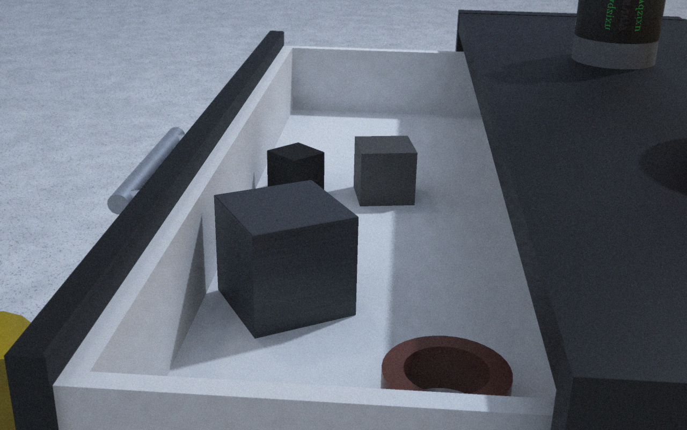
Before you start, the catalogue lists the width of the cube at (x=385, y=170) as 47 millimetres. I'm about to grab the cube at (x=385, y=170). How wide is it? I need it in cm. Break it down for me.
Physical span: about 4.7 cm (as stated)
Answer: 4.7 cm
